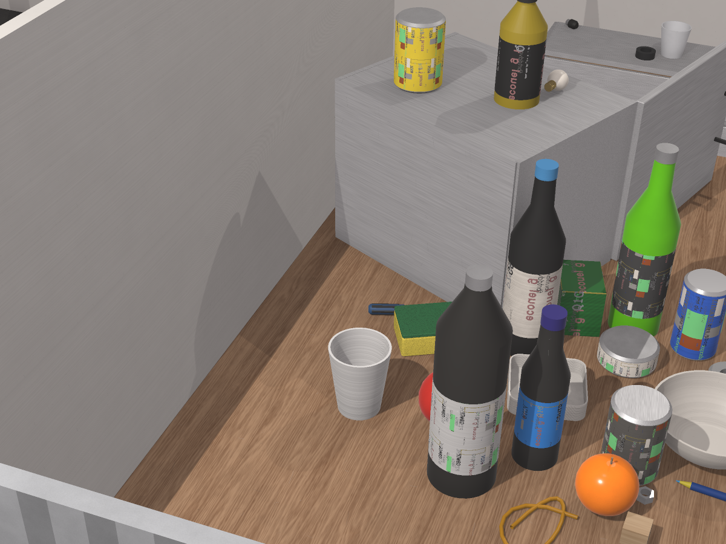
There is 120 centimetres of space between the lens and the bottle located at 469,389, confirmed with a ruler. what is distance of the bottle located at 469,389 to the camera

120 centimetres

